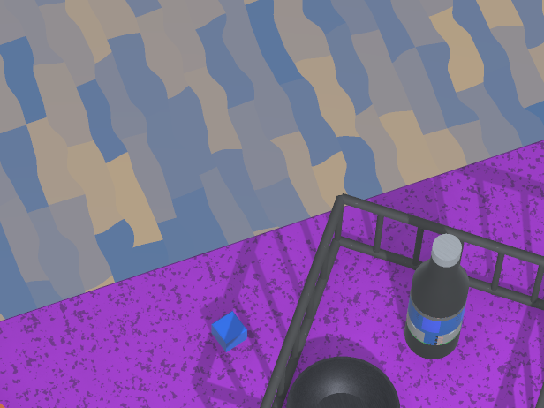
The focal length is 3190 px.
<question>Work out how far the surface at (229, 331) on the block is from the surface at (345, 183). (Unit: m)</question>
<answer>about 0.93 m</answer>
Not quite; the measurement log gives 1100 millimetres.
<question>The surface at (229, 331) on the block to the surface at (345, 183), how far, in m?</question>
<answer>1.1 m</answer>
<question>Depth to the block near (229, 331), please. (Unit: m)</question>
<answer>about 4.07 m</answer>
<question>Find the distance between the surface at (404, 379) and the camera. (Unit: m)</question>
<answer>about 4.08 m</answer>
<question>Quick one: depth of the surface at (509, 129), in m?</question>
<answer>about 5.19 m</answer>
